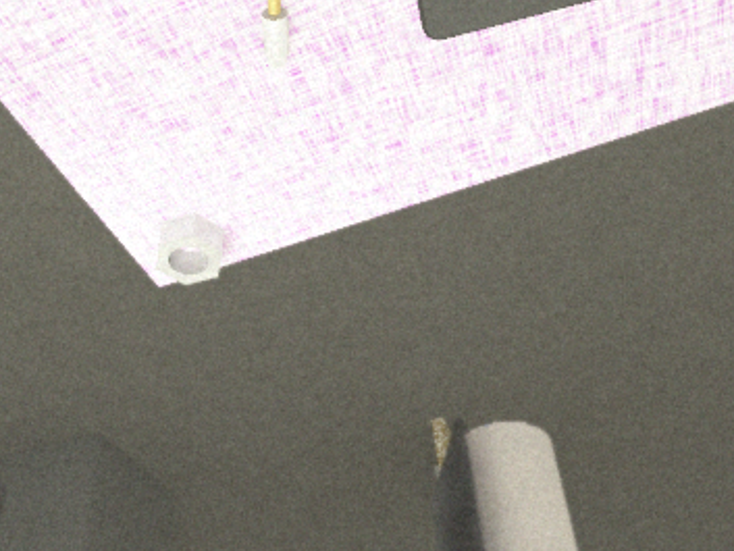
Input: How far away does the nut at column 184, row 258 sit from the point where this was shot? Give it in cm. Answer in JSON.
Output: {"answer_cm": 50}
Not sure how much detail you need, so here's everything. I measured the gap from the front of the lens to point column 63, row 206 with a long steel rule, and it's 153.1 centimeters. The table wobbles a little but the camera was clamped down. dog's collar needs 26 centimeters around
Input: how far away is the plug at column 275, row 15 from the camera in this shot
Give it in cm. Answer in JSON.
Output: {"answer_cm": 37.1}
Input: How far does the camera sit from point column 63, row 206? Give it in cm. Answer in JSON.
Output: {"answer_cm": 153.1}
